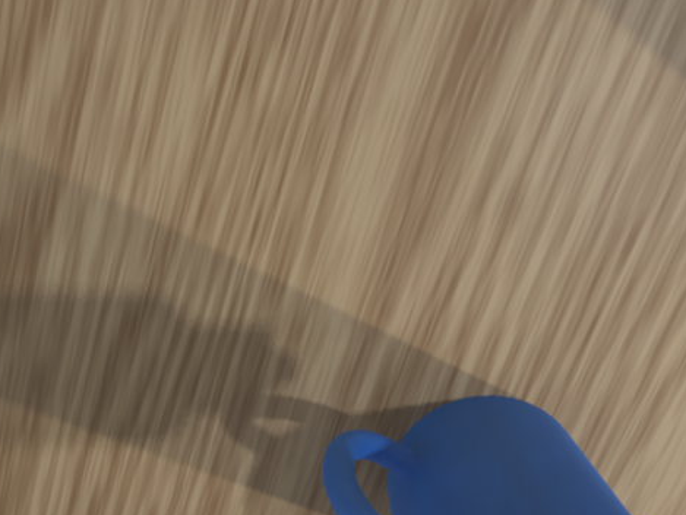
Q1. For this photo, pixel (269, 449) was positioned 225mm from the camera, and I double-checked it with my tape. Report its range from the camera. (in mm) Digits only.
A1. 225

